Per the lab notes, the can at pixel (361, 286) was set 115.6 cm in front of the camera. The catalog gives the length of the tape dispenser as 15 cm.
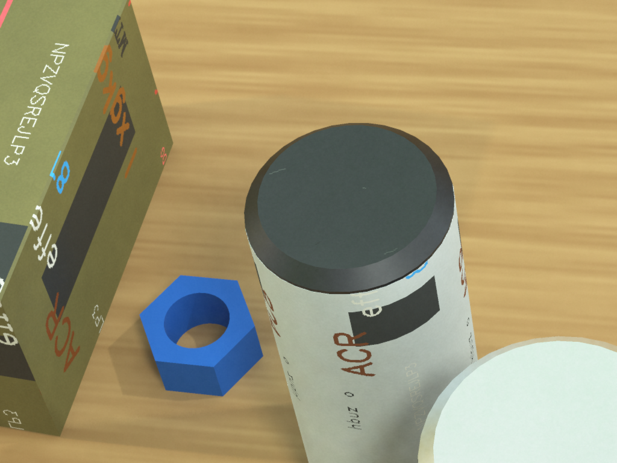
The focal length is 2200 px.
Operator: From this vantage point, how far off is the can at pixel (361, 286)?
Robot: 115.6 cm
